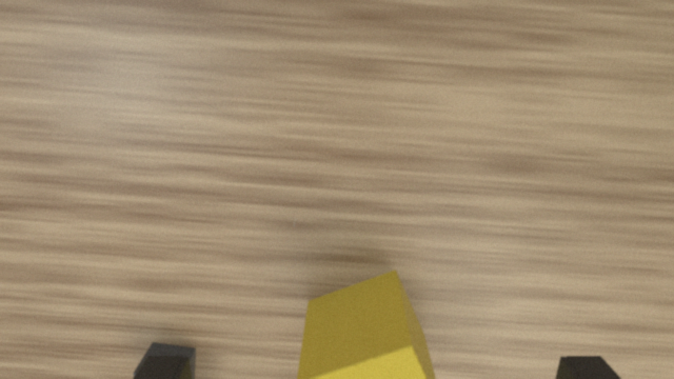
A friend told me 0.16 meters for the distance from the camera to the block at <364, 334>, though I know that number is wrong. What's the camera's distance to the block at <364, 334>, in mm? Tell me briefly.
185 mm from the camera.

